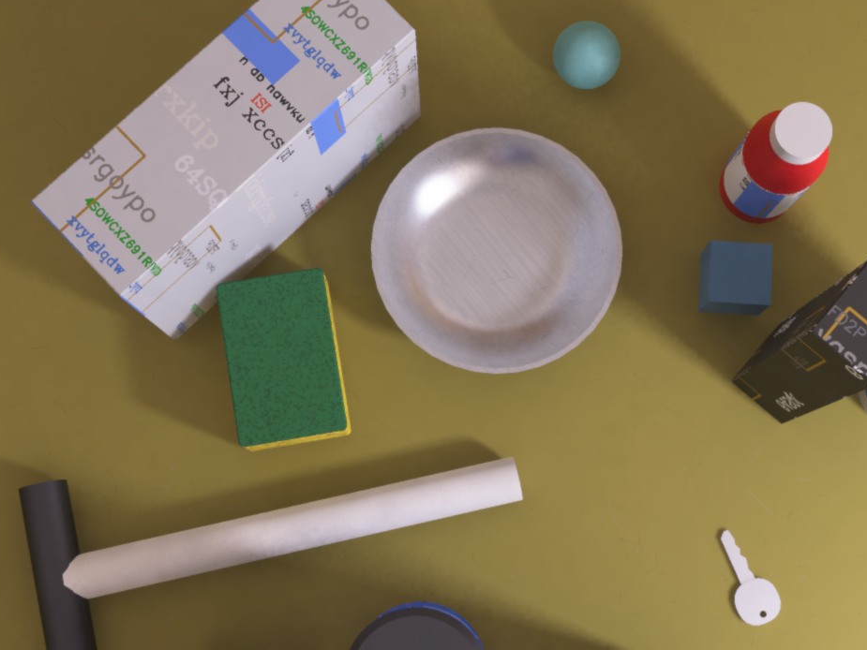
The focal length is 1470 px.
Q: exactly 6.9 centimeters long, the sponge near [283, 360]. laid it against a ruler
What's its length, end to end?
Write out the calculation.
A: True size = 6.9 cm (from the question)
Answer: 6.9 cm
